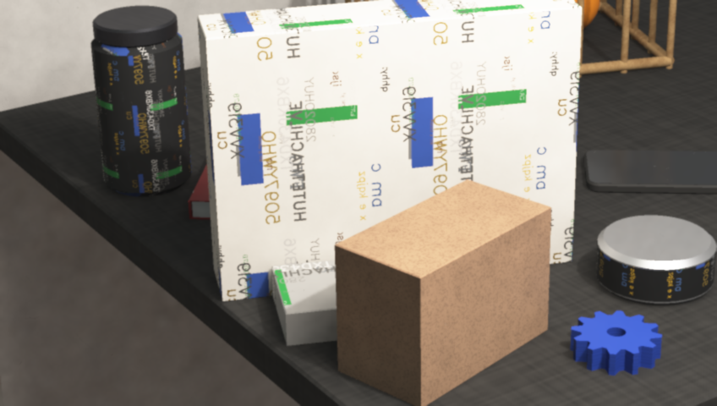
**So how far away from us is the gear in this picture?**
The distance between the lens and the gear is 1048mm.

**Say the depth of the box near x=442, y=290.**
Along the camera's viewing axis, the box near x=442, y=290 is 991mm out.

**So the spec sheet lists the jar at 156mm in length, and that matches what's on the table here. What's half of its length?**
That would be 78mm.

